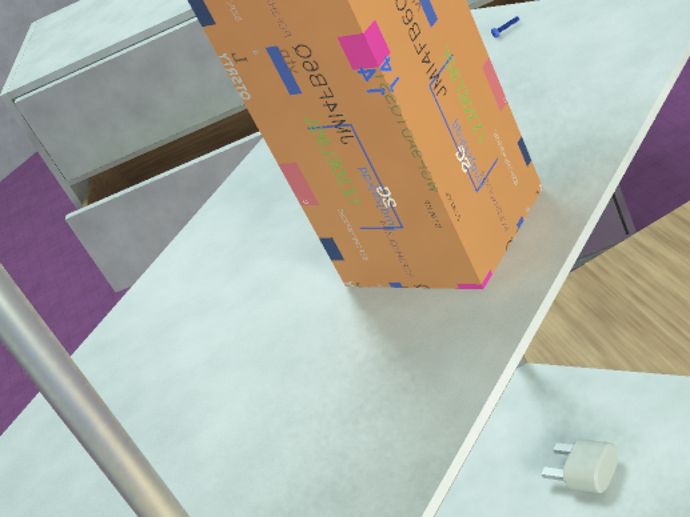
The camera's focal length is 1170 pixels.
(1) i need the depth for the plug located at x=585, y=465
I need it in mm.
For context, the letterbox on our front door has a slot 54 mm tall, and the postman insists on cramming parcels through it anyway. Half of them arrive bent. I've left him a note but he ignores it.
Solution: Roughly 773 mm.
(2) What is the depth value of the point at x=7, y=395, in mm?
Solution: Roughly 2764 mm.
